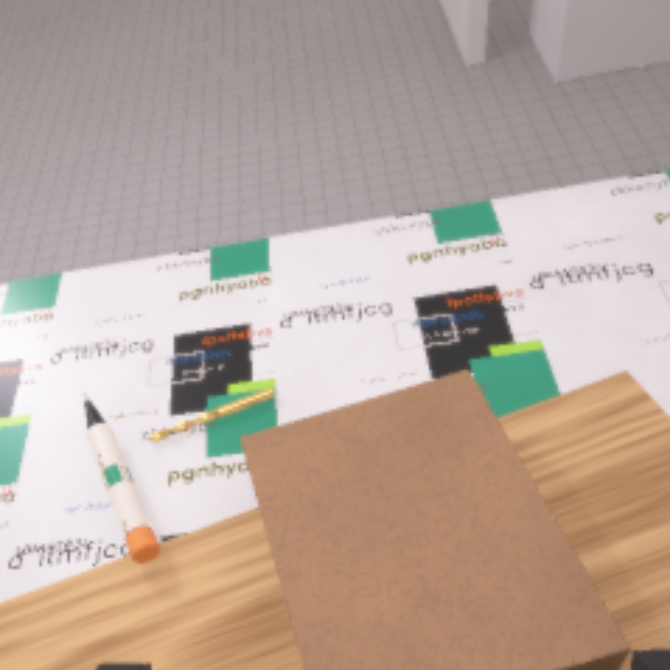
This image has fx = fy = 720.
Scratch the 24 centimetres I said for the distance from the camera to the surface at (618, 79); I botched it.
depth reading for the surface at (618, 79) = 193.9 centimetres
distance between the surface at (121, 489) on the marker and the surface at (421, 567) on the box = 17.5 centimetres
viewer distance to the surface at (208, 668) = 32.1 centimetres
